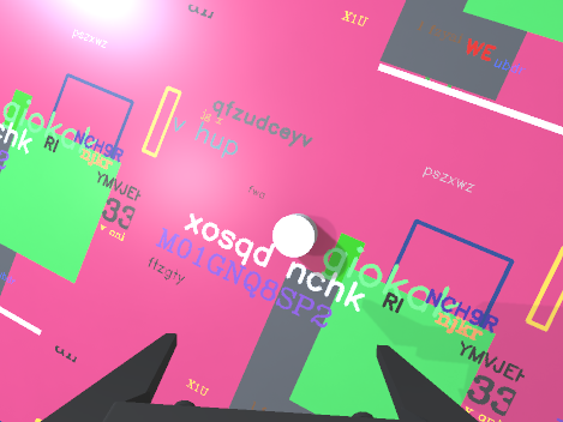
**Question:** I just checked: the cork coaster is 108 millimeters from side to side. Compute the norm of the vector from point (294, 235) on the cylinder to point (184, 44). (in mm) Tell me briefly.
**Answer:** Estimated: 151 millimeters.

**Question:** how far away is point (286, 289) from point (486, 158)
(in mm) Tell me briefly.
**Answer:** About 144 millimeters apart.

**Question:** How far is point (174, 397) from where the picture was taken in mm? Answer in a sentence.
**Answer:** The camera is 276 millimeters from point (174, 397).

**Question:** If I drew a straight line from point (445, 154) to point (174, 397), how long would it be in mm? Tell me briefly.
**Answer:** Roughly 237 millimeters in a straight line.

